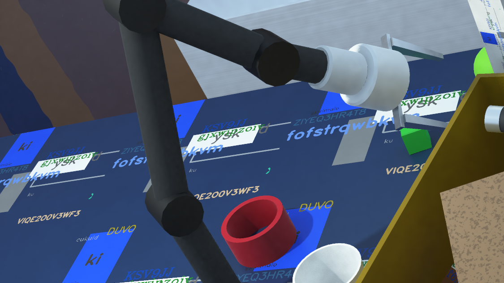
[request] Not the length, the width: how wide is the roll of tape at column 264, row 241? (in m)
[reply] Probably around 0.09 m.
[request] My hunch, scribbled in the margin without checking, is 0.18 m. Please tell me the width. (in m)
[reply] 0.09 m
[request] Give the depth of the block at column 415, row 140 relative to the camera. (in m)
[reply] Estimated at 1.47 m.
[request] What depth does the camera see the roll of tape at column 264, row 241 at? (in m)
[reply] That's 1.4 m.
